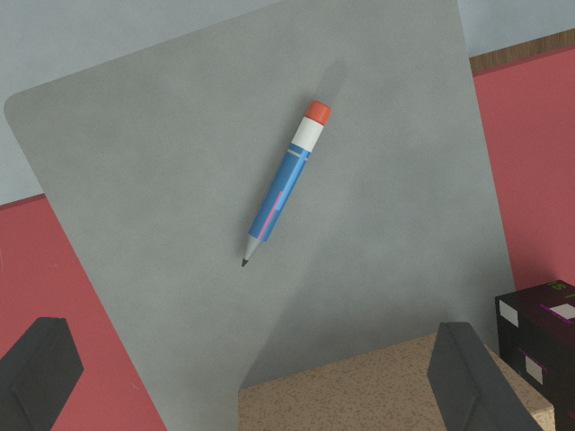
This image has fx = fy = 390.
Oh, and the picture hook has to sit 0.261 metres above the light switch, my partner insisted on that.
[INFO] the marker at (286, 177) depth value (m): 0.214
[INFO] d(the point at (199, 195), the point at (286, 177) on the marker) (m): 0.051
